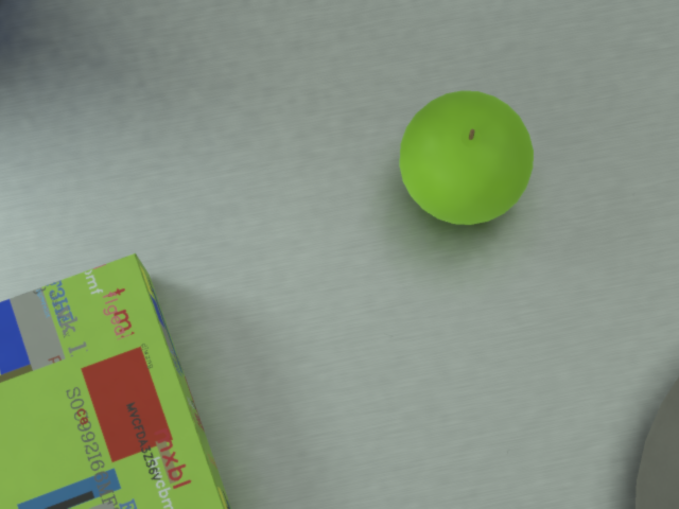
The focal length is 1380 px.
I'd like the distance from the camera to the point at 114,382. About 27.8 inches from the camera.
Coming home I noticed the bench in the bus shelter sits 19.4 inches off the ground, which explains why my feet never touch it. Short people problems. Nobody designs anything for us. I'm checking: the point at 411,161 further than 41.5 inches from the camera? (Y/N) N
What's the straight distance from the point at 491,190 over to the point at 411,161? Estimated: 1.8 inches.
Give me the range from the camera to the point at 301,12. The point at 301,12 sits about 31.9 inches away.
